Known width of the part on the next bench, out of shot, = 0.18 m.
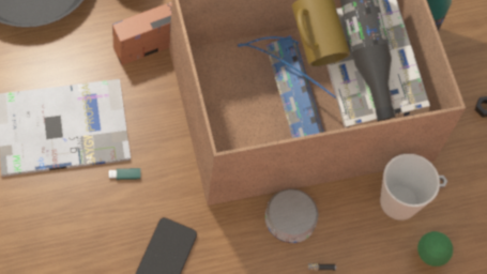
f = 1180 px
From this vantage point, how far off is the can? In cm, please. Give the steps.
Actual size ≈ 8.4 cm
Edges: (265, 215), (317, 215)
Size in pixels = 317 − 265 = 52 px
Distance from the camera = focal length × actual size ÷ size in pixels = 1180 × 8.4 ÷ 52 = 190.6 cm
